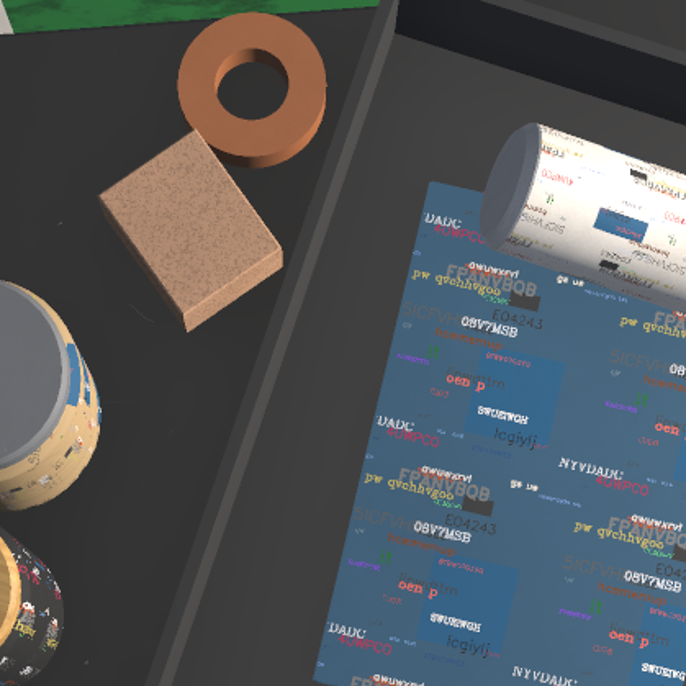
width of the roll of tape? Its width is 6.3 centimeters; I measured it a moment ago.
6.3 centimeters.
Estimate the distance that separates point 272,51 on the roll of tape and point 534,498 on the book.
22.4 centimeters.
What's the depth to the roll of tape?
97.4 centimeters.
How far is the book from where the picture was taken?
94.9 centimeters.
